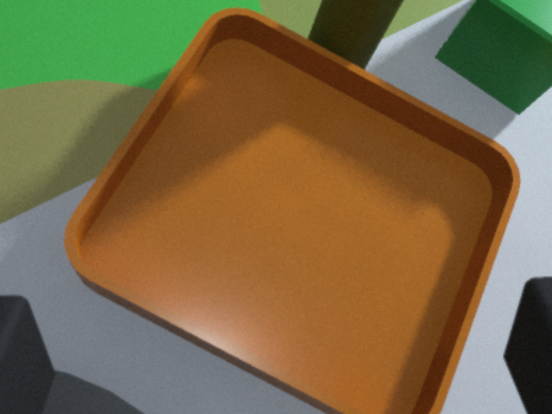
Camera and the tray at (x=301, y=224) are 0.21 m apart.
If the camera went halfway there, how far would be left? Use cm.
10.5cm
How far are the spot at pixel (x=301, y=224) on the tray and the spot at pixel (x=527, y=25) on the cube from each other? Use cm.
10.6cm
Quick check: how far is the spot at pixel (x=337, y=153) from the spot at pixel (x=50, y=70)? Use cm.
10.9cm
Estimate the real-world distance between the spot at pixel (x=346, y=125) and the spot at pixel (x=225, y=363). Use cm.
9.8cm
